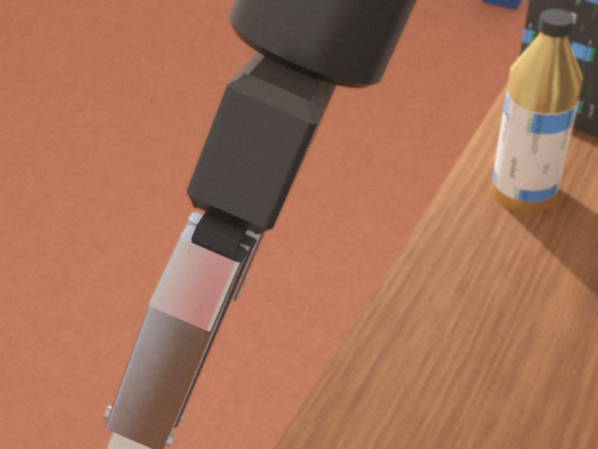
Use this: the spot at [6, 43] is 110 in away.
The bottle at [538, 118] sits 35.1 in from the camera.
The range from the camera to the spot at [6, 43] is 110 in.
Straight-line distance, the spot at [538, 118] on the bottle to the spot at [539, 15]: 7 in.
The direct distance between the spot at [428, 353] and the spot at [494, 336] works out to 2.5 in.
